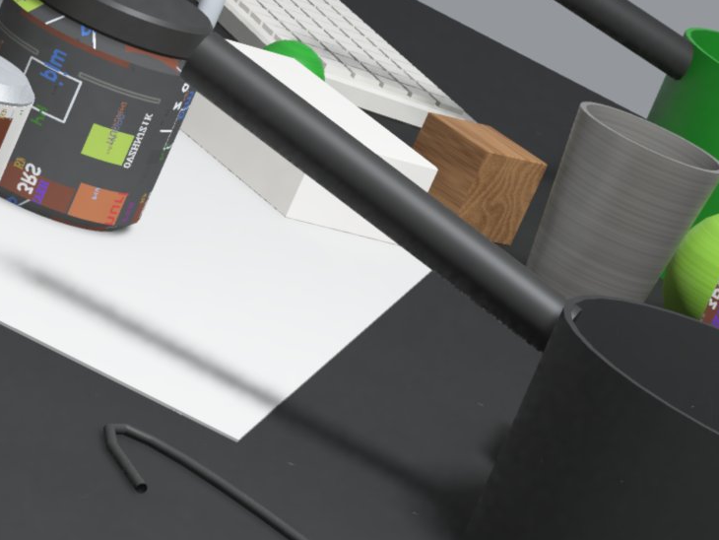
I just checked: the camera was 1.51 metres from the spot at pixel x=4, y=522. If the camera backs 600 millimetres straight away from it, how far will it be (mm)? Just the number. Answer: 2110
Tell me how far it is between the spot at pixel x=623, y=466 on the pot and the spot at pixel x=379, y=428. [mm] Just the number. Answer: 256
